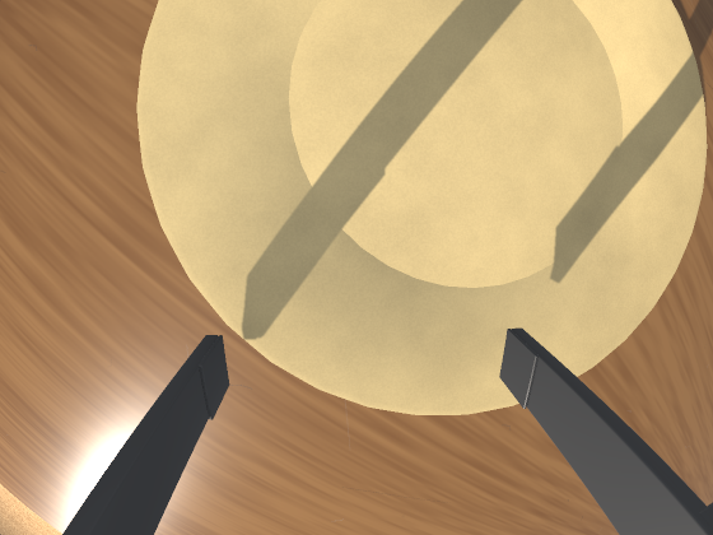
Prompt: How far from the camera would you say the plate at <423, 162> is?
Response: About 121 mm from the camera.

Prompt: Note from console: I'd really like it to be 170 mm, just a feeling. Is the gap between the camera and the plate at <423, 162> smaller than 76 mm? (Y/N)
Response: N

